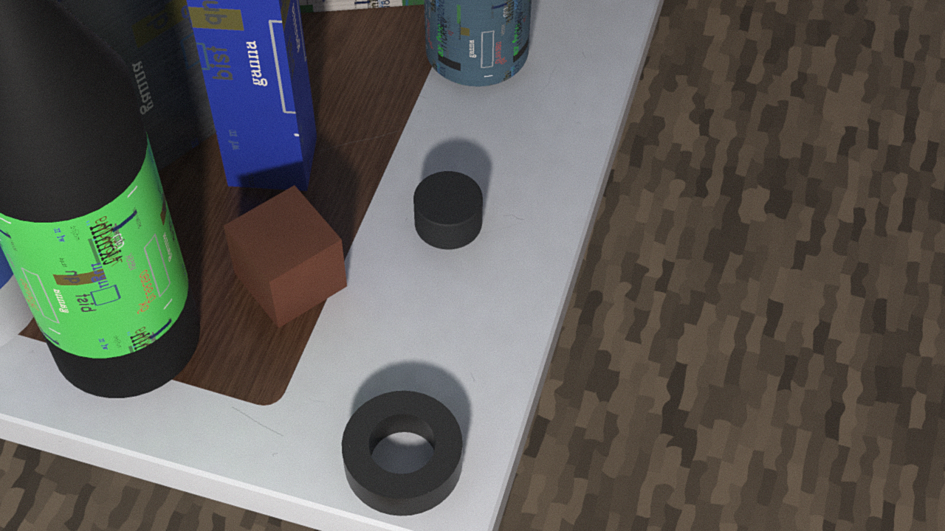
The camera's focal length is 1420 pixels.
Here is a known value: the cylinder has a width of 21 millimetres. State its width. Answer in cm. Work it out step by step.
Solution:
Actual span = 2.1 cm, as given
There's nothing to calculate: the width is 2.1 cm.
